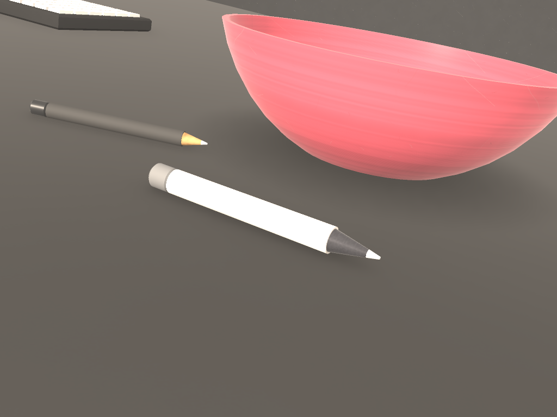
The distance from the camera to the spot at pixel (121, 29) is 65 cm.
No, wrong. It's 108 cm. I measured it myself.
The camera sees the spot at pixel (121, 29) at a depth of 108 cm.
